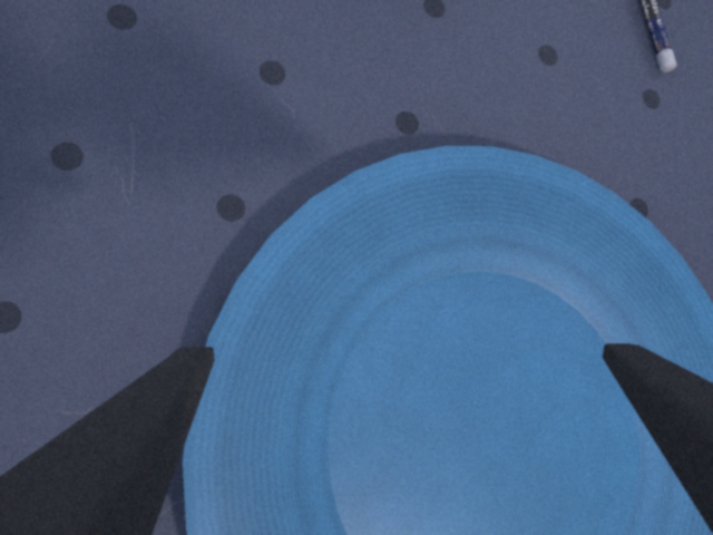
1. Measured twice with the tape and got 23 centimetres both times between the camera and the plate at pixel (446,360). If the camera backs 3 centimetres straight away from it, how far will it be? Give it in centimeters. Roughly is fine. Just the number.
26
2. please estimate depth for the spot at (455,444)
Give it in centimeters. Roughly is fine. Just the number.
22
